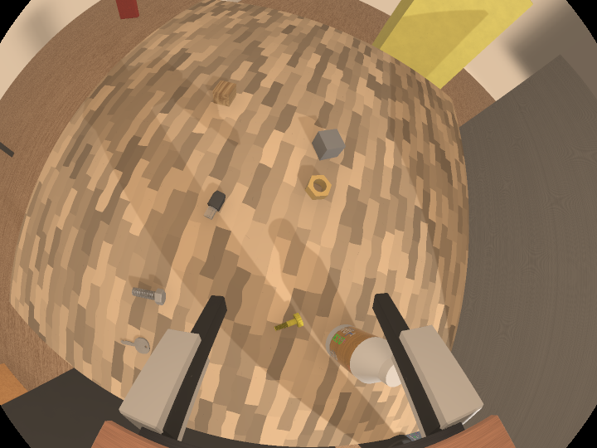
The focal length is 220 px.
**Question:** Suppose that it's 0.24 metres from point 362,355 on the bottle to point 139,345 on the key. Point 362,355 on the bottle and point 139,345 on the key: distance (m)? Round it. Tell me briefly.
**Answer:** You said it's 0.24 metres.

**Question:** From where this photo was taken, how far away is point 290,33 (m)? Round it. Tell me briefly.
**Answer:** The depth is 0.34 metres.

